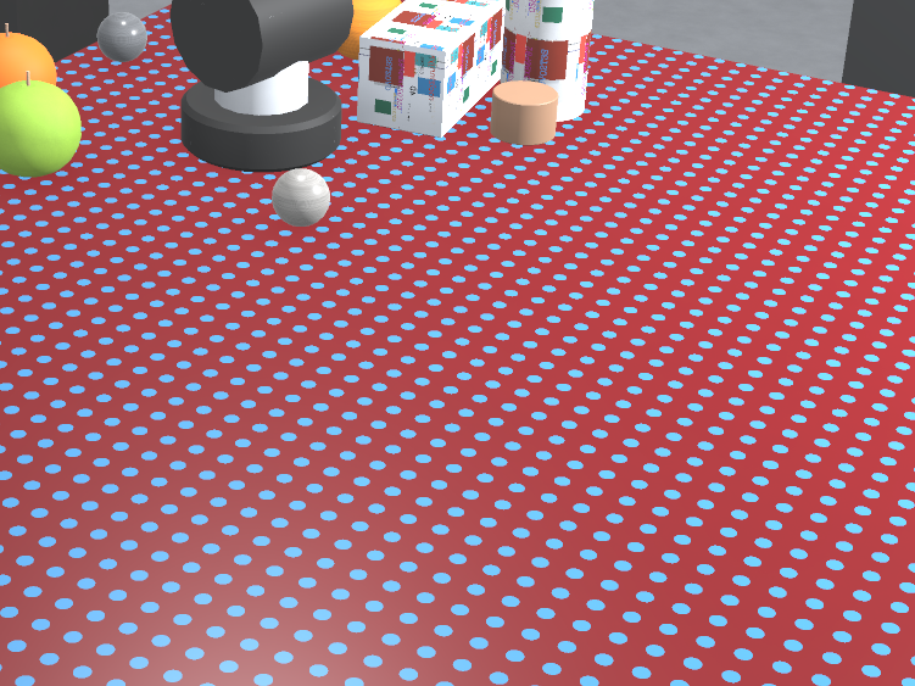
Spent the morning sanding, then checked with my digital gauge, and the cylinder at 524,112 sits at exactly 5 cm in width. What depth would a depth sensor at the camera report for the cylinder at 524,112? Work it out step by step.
Actual span = 5.0 cm (given)
Edge pixels: (491, 110), (555, 115)
Span in pixels = √((555 − 491)² + (115 − 110)²) = 64 px
Focal length ≈ 1900 px
Depth = focal length × actual span ÷ span in pixels = 1900 × 5.0 ÷ 64 = 148.4 cm
